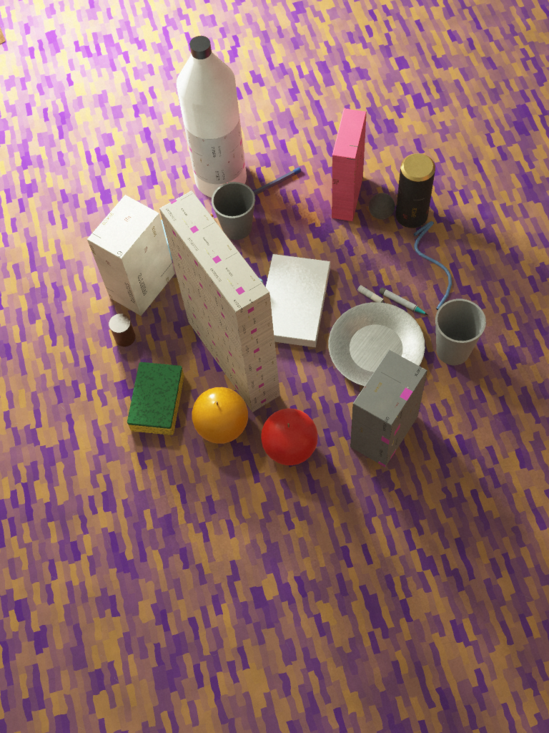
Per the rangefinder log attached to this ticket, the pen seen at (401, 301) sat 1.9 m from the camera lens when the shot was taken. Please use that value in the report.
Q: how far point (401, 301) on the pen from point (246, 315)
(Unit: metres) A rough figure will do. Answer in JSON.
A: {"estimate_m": 0.5}
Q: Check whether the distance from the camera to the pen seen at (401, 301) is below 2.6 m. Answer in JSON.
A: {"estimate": true}
